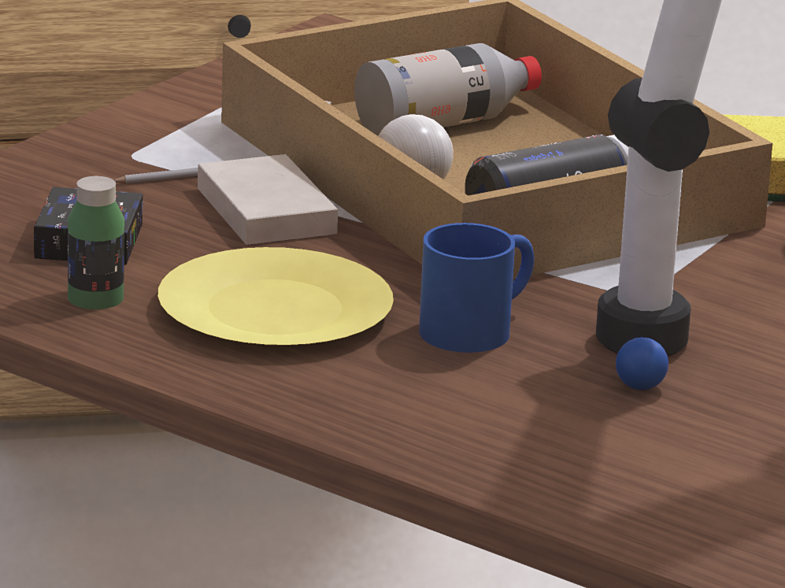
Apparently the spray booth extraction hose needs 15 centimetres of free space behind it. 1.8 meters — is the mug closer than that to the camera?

nope

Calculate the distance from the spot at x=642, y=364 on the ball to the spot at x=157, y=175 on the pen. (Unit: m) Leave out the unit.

0.54

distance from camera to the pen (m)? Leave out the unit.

2.85

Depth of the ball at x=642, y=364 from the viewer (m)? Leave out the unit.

2.49

